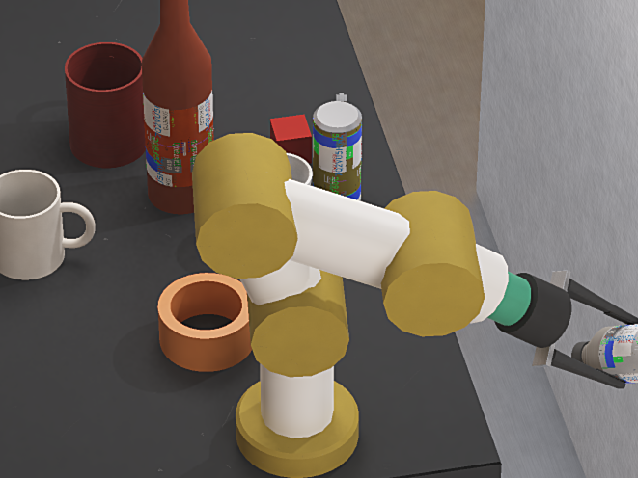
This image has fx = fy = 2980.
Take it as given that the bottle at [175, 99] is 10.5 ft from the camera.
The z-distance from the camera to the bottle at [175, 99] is 10.5 ft.
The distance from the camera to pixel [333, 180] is 10.7 ft.
